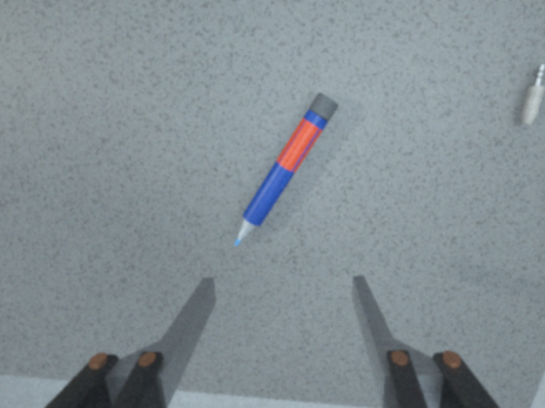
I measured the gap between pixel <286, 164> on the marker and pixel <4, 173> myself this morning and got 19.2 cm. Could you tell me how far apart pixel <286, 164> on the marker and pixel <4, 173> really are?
19.2 cm
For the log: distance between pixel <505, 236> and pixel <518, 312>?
about 6.2 cm
